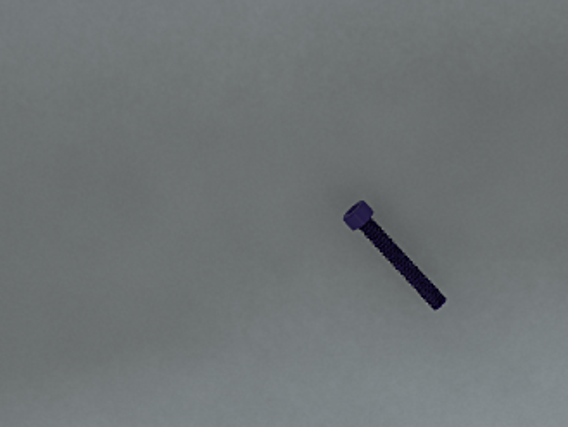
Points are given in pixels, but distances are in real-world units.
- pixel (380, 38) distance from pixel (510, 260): 2.2 inches
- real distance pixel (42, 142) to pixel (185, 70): 1.4 inches
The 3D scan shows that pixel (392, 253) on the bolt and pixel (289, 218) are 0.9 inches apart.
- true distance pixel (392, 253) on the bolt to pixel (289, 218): 0.9 inches
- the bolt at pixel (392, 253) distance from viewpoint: 7.8 inches
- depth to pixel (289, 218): 8 inches
